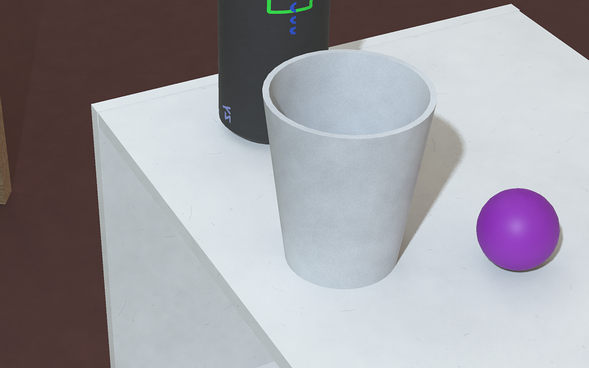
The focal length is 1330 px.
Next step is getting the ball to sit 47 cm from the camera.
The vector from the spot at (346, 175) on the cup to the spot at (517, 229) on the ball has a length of 9 cm.
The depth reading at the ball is 62 cm.
